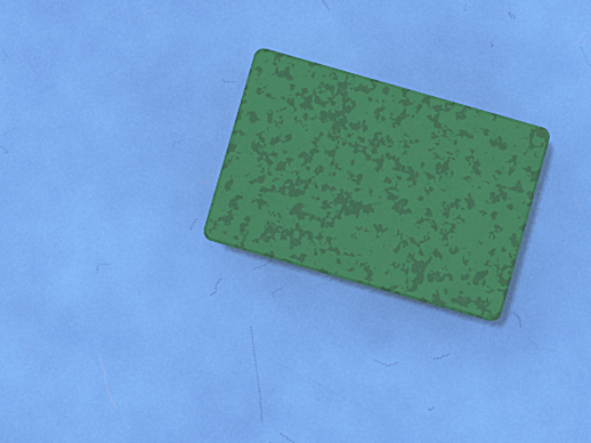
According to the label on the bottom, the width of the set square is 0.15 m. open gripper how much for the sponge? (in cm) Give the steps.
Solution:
Distance ~ 51.0 cm
Edge pixels: (350, 279), (404, 88)
Size in the image = sqrt((404 - 350)**2 + (279 - 88)**2) = 198 px
Focal length ~ 1530 px
Physical size = distance * size in the image / focal length = 51.0 * 198 / 1530 = 6.6 cm
